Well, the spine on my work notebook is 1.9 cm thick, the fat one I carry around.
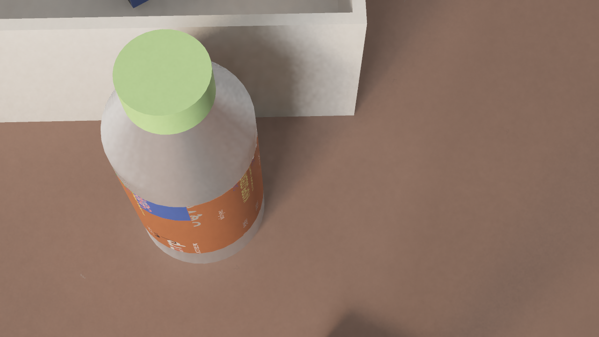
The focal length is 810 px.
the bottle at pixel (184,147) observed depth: 25.5 cm.
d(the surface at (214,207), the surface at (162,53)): 6.3 cm.
